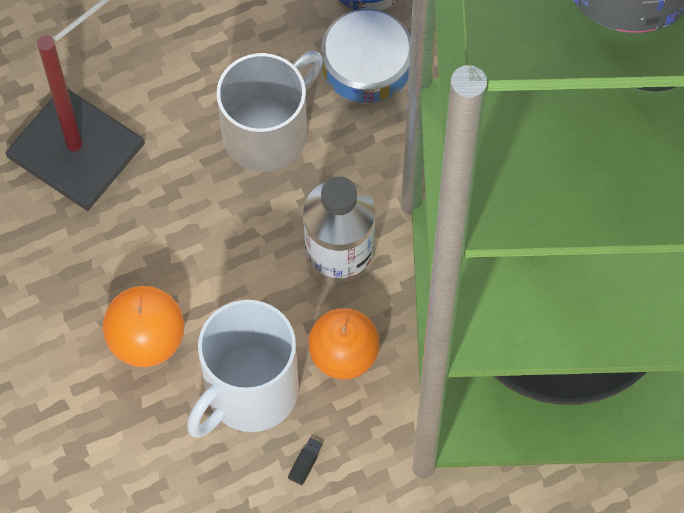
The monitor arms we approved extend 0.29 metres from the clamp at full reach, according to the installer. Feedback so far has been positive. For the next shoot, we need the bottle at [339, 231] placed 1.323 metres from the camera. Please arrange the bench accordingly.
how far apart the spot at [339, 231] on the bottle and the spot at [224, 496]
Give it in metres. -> 0.246 metres
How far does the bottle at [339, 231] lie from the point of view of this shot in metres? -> 1.667 metres
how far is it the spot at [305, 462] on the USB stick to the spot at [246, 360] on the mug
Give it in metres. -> 0.107 metres
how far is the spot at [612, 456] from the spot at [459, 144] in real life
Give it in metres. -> 0.642 metres
